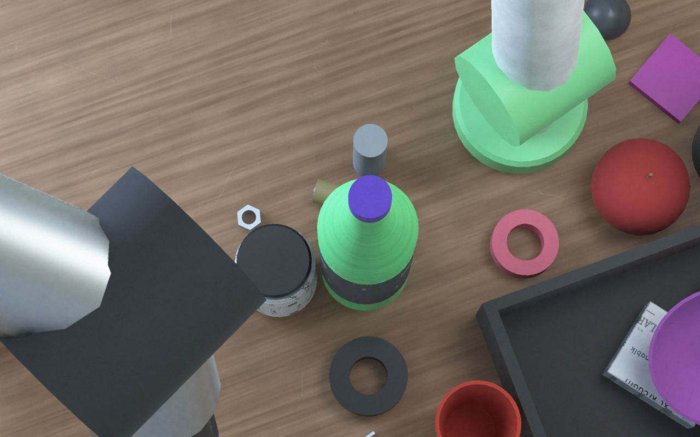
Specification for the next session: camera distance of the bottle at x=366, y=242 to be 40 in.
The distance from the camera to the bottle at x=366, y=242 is 46.3 in.
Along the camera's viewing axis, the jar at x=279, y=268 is 51.2 in out.
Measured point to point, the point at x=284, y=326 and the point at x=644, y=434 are 12.5 in apart.
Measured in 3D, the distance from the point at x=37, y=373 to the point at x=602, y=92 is 30.7 in.
